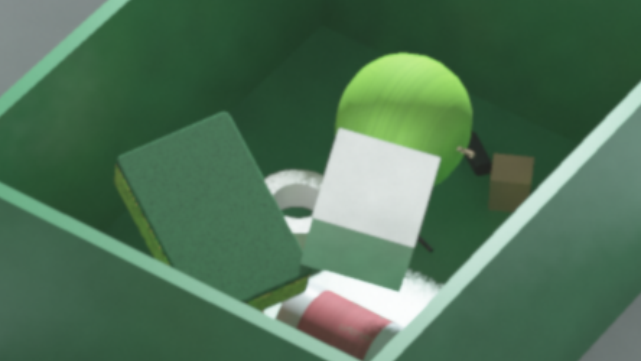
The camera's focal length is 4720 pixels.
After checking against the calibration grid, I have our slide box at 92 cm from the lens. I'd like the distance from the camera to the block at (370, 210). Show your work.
True size ≈ 5.8 cm
Endpoints: (319, 196), (419, 225)
Apparent size = sqrt((419 - 319)^2 + (225 - 196)^2) = 104 px
Depth = focal length * true size / apparent size = 4720 * 5.8 / 104 = 263.2 cm
